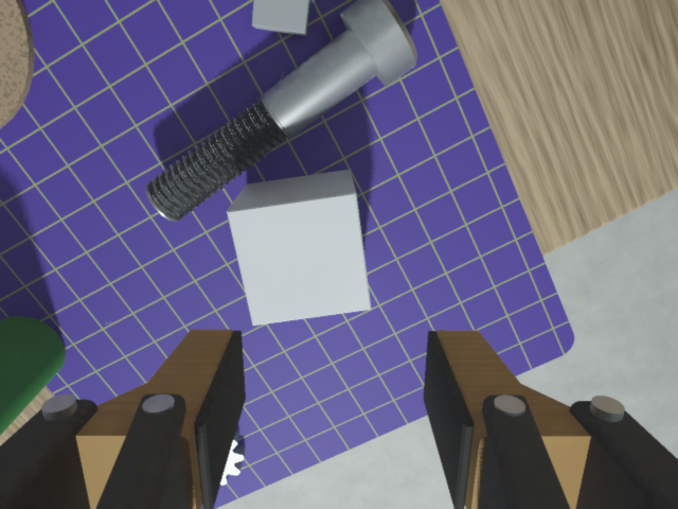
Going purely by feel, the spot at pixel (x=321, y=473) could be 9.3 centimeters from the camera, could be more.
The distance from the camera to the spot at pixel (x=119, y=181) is 21.1 centimeters.
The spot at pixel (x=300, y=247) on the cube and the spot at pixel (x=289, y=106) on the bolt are 5.2 centimeters apart.
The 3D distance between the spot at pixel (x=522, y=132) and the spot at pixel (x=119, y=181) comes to 17.7 centimeters.
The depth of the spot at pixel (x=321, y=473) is 107.7 centimeters.
